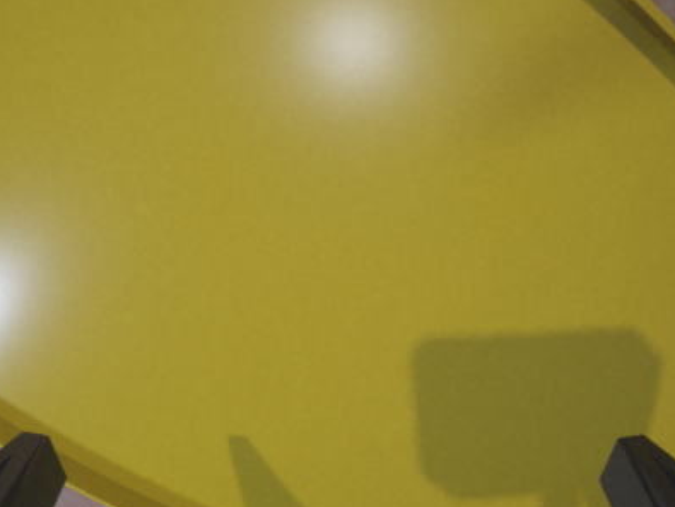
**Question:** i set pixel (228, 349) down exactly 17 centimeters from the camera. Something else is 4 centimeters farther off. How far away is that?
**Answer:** 21 centimeters

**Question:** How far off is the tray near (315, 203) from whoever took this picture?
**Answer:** 14.6 centimeters

